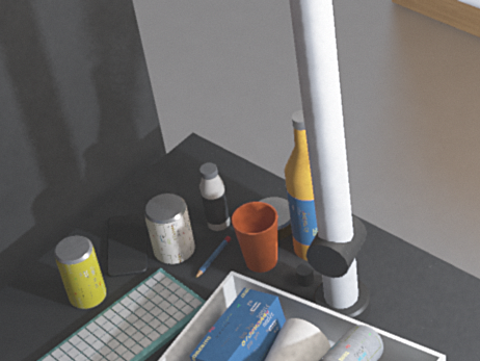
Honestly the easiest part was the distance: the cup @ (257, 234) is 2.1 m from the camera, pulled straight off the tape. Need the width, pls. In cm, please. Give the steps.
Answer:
Distance = 210.0 cm (as stated)
Endpoints: (237, 237), (276, 237)
Size in the image = 276 - 237 = 39 px
Focal length ≈ 1250 px
Physical size = distance · size in the image / focal length = 210.0 · 39 / 1250 = 6.6 cm
